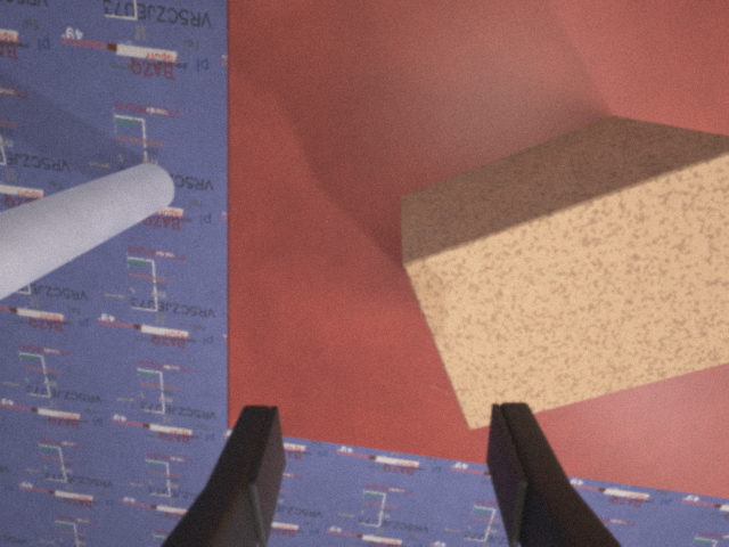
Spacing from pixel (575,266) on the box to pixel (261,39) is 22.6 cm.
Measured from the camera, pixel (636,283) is 19.6 cm away.
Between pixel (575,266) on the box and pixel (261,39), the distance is 22.6 cm.
